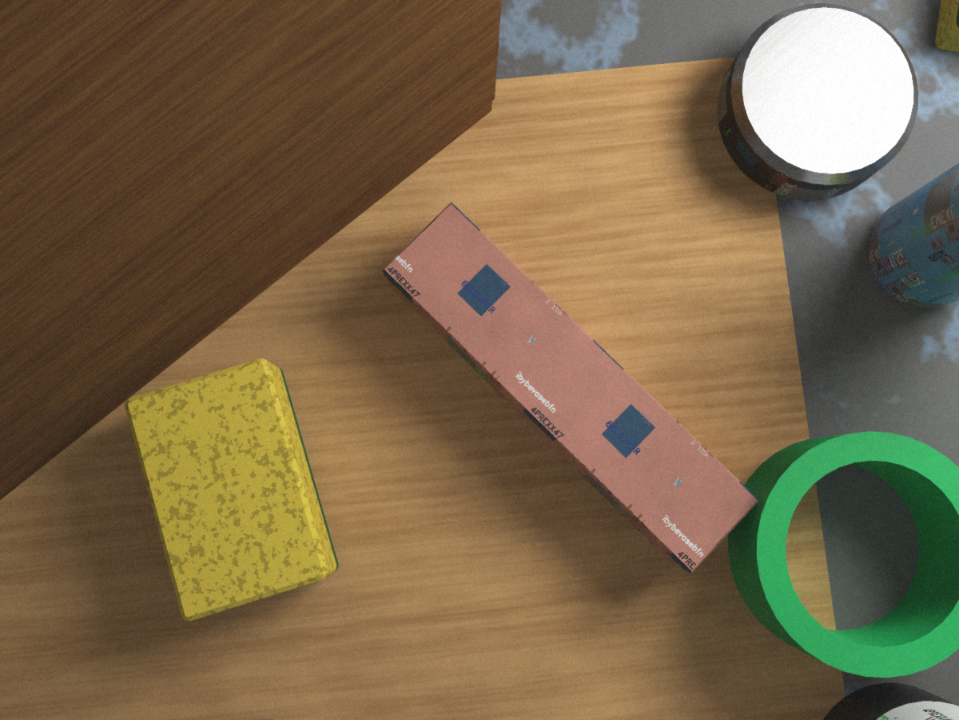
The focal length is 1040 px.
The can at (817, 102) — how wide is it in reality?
8.8cm
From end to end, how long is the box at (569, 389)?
18.4cm
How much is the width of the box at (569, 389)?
4.5cm
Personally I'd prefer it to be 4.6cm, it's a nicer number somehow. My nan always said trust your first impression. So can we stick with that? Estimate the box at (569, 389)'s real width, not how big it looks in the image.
4.5cm
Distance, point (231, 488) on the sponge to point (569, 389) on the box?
14.9cm
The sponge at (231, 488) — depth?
43.8cm
